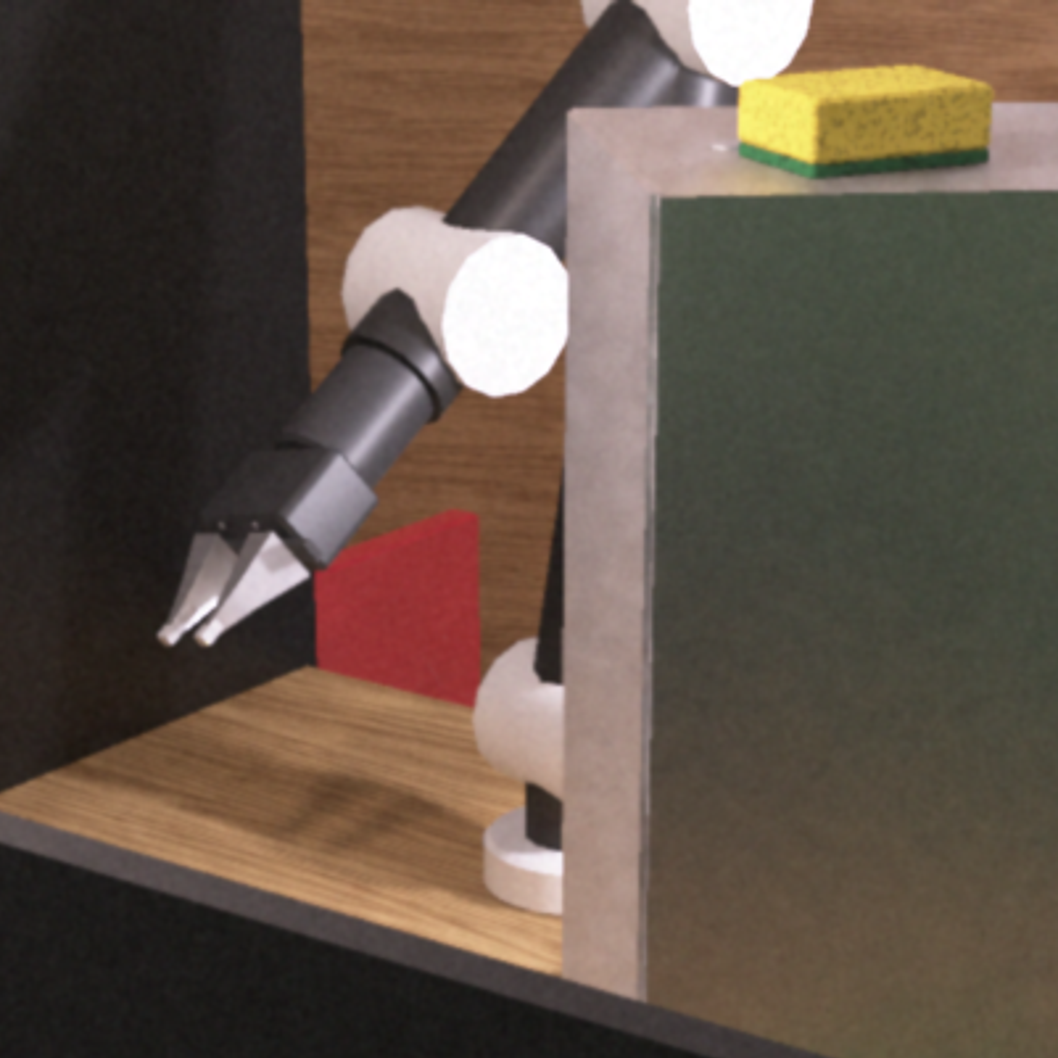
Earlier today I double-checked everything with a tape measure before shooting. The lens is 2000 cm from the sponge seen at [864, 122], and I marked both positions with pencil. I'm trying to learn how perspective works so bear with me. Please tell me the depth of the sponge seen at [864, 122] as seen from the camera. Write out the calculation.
2000 cm can't be right, so I'll go by the picture.
Real size ≈ 10.3 cm
Edges: (740, 131), (990, 112)
Size in pixels = √((990 − 740)² + (131 − 112)²) = 251 px
Focal length ≈ 3280 px
Depth = focal length × real size / size in pixels = 3280 × 10.3 / 251 = 134.6 cm
